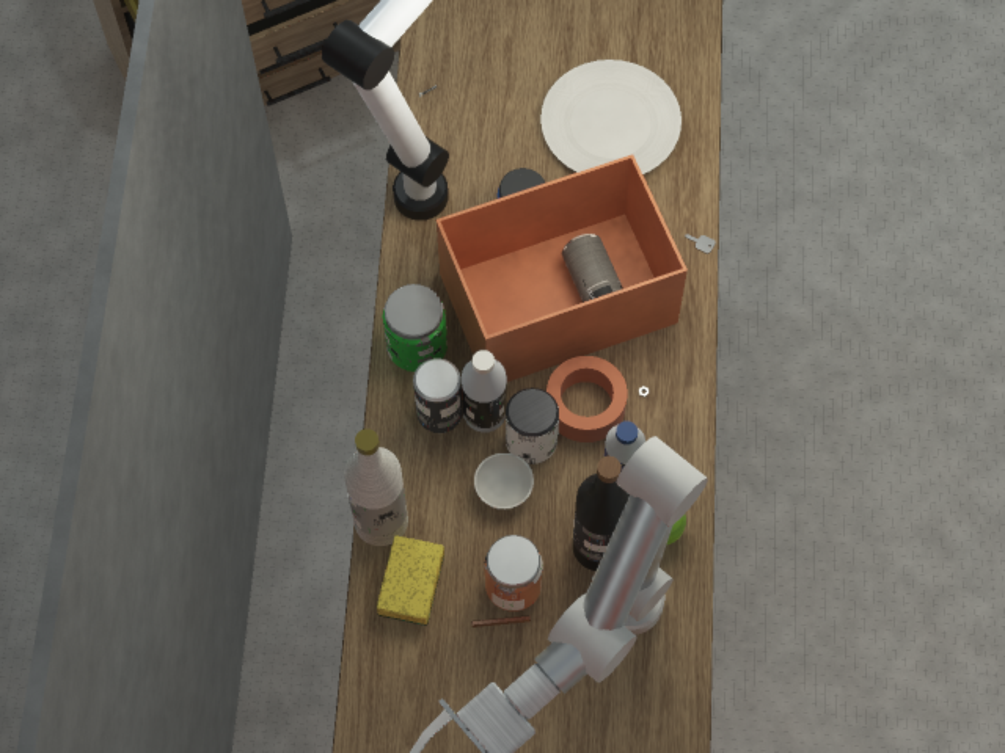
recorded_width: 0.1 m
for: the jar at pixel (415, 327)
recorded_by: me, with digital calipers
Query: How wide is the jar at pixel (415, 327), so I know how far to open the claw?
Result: 0.1 m
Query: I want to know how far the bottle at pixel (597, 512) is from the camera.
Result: 3 m
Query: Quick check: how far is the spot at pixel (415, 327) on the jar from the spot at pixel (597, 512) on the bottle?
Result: 0.48 m
